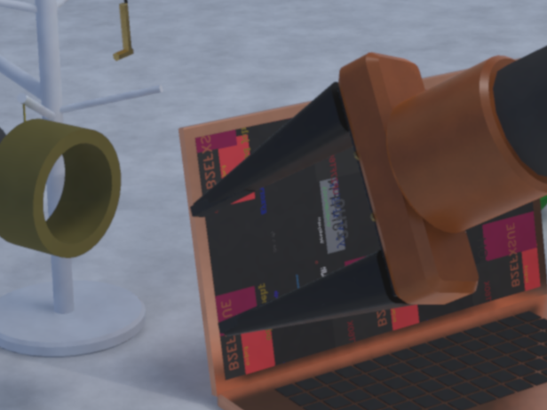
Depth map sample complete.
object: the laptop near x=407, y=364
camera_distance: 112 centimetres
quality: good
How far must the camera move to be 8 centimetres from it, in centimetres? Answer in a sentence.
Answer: That would be 104 centimetres.
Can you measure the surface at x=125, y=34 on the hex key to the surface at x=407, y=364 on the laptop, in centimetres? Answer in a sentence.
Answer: The direct distance between the surface at x=125, y=34 on the hex key and the surface at x=407, y=364 on the laptop works out to 32 centimetres.
